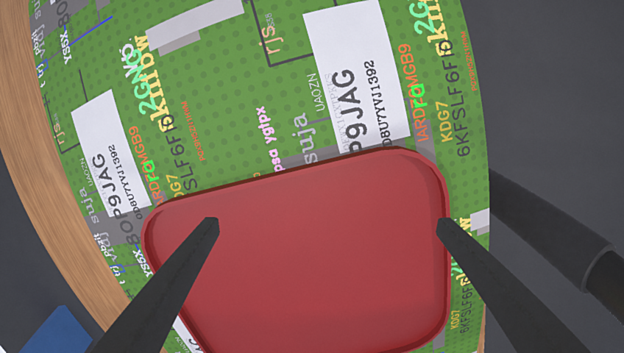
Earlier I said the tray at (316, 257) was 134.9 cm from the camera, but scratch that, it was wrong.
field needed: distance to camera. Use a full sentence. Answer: Seen from the camera, the tray at (316, 257) lies at a depth of 26.1 cm.
